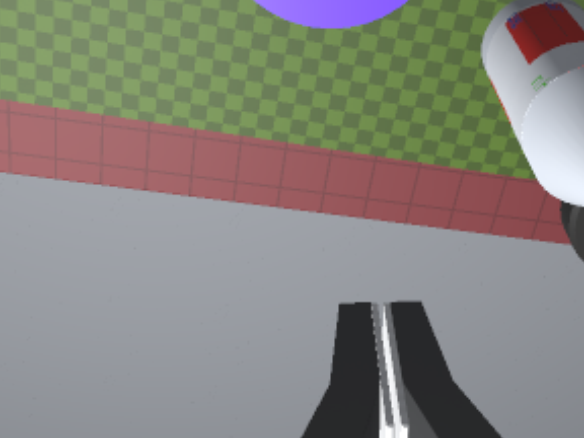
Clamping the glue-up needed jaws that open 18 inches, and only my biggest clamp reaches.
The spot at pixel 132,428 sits 77 inches from the camera.
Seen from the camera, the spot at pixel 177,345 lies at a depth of 71 inches.
